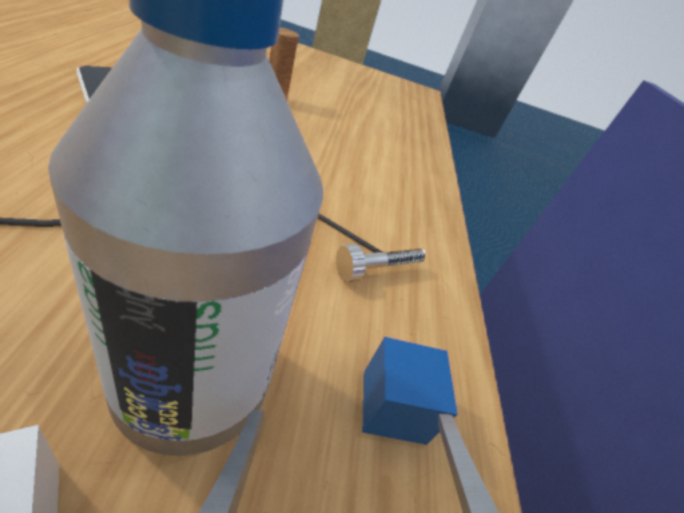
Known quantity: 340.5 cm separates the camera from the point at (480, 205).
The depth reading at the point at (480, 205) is 340.5 cm.
